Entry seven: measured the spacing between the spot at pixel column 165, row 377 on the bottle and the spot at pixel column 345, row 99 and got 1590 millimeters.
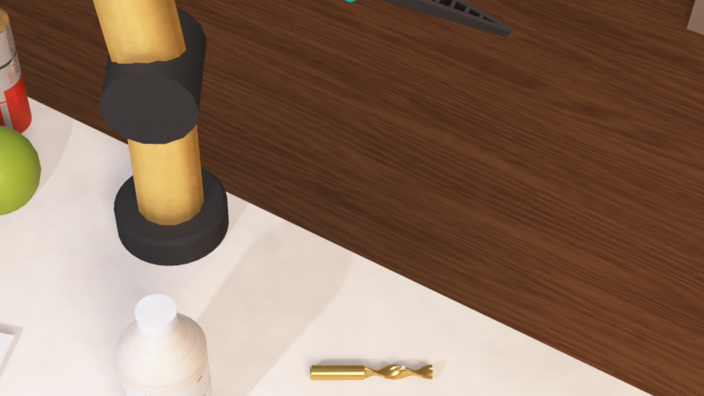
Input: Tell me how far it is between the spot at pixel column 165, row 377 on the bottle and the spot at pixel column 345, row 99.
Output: A string stretched from the spot at pixel column 165, row 377 on the bottle to the spot at pixel column 345, row 99 would measure 1590 millimeters.
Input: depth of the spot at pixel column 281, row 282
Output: The z-distance from the camera to the spot at pixel column 281, row 282 is 1079 millimeters.
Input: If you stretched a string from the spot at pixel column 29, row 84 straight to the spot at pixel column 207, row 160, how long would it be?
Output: A string stretched from the spot at pixel column 29, row 84 to the spot at pixel column 207, row 160 would measure 422 millimeters.
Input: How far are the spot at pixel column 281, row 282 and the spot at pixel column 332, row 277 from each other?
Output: Measured in 3D, the distance from the spot at pixel column 281, row 282 to the spot at pixel column 332, row 277 is 46 millimeters.
